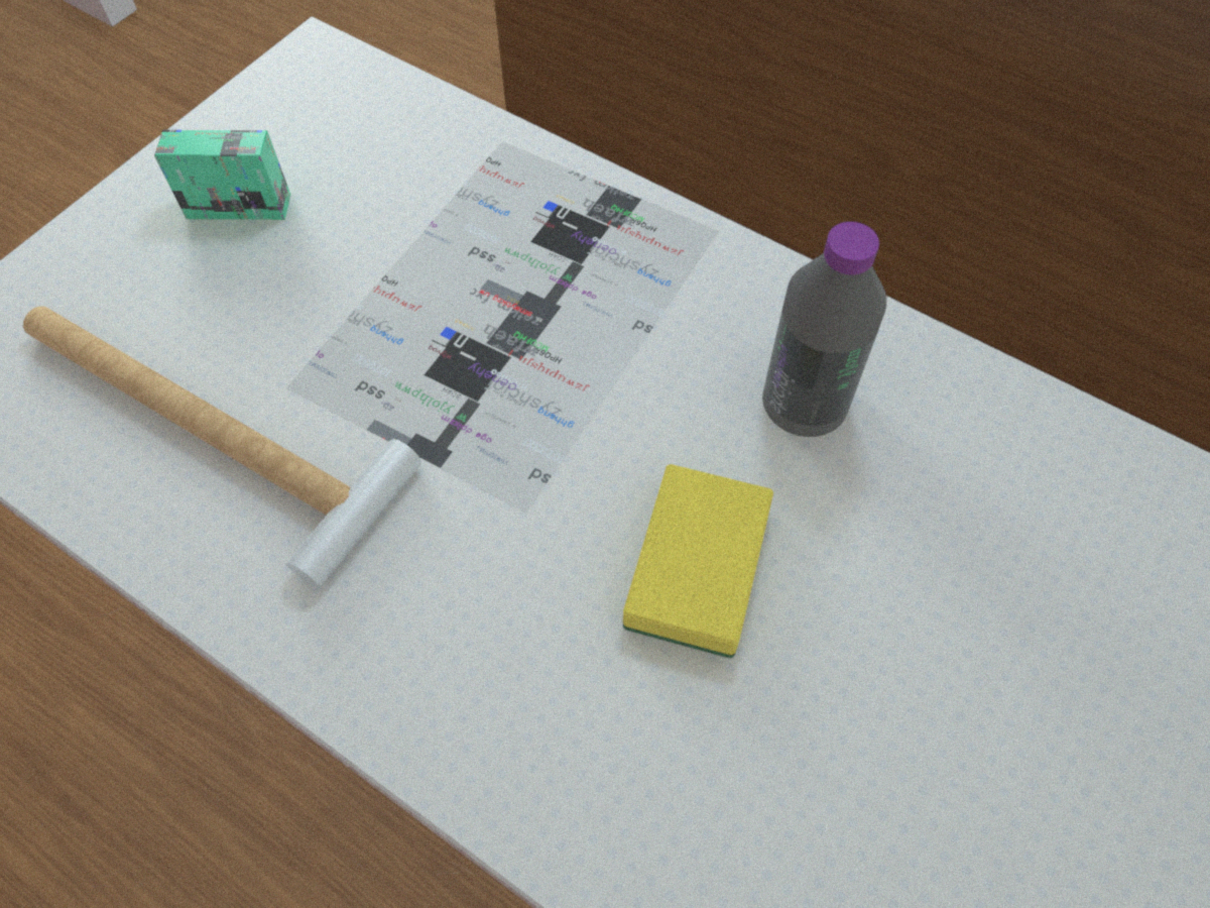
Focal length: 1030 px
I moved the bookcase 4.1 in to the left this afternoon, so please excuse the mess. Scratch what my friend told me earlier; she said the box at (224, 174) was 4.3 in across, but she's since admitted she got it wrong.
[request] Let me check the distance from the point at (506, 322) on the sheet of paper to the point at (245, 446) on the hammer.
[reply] roughly 8.4 in
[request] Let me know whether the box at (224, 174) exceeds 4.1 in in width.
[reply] nope
